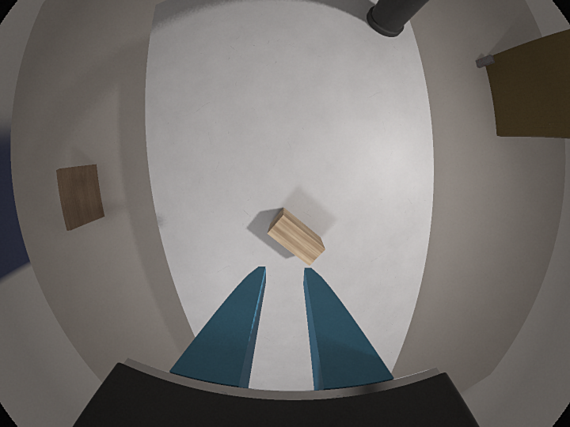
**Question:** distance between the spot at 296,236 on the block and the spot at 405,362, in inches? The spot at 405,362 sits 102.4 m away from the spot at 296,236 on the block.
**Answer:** Roughly 102.4 inches. The 102.4 m figure must have the wrong number or unit.

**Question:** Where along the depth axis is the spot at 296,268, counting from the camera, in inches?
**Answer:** 18 inches.

